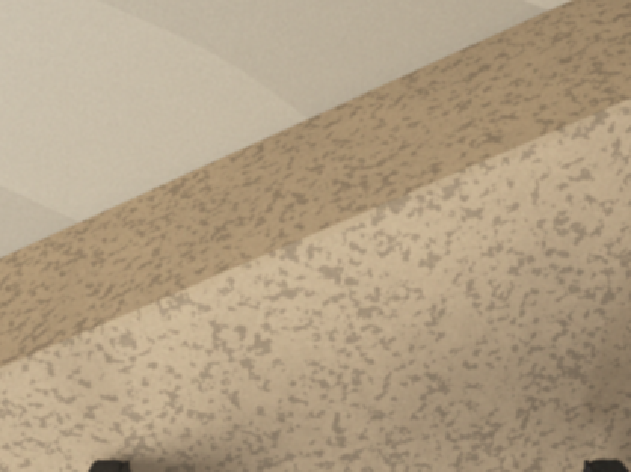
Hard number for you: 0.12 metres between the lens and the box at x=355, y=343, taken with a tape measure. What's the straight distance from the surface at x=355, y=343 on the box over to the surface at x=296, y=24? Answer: 0.055 metres
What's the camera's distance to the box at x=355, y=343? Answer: 0.12 metres
